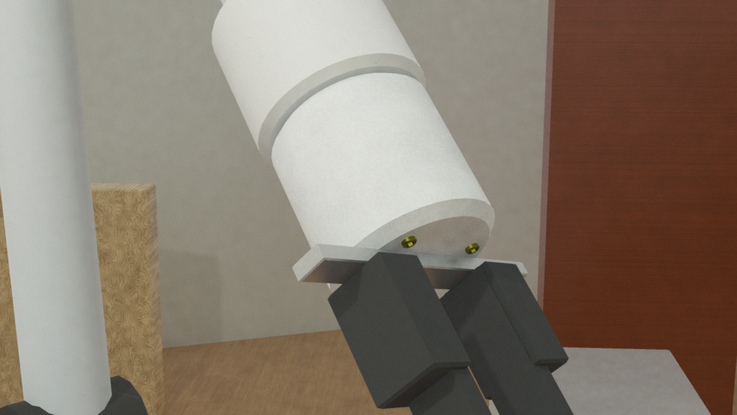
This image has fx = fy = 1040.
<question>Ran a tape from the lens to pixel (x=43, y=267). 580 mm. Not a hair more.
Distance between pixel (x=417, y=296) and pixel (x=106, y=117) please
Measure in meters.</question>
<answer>3.072 metres</answer>
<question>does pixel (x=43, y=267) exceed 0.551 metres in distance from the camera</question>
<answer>Yes</answer>
